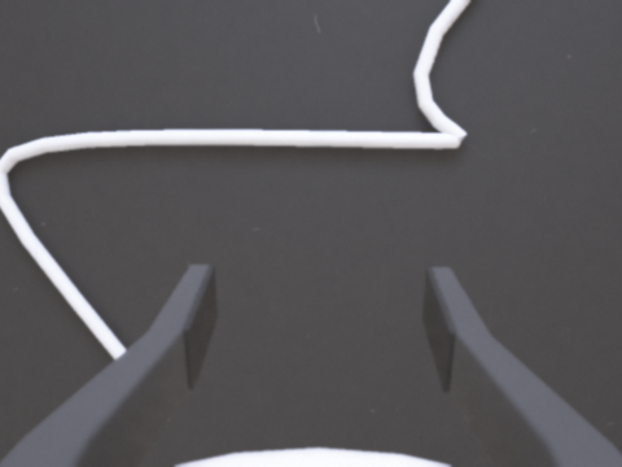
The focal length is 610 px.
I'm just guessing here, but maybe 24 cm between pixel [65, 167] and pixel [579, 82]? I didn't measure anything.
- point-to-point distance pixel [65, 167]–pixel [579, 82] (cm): 21
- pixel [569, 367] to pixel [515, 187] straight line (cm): 7
